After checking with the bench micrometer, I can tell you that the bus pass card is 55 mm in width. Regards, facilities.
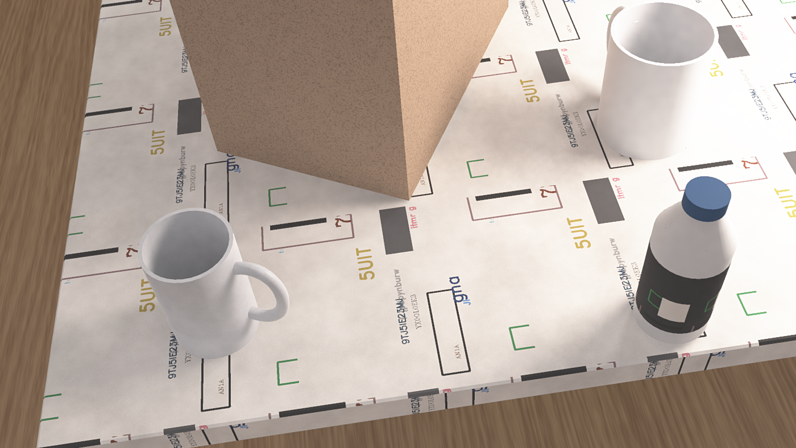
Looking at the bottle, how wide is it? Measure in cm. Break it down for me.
Distance ≈ 61.8 cm
Endpoints: (648, 246), (726, 272)
Apparent span = √((726 - 648)² + (272 - 246)²) = 82 px
Focal length ≈ 870 px
Physical span = distance · apparent span / focal length = 61.8 · 82 / 870 = 5.8 cm
